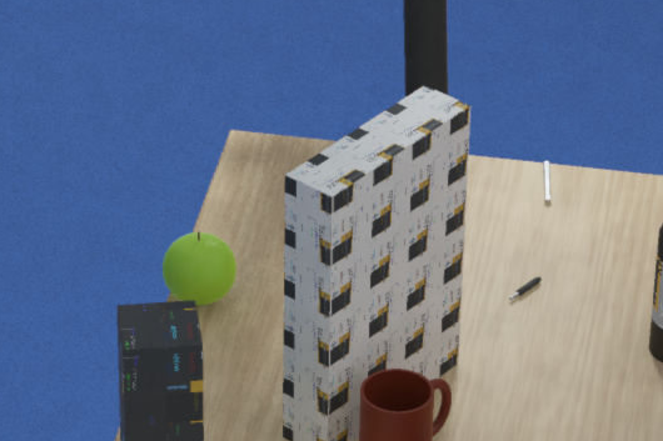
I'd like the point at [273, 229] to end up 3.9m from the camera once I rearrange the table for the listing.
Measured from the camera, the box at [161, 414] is 2.83m away.
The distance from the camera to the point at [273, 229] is 3.32m.
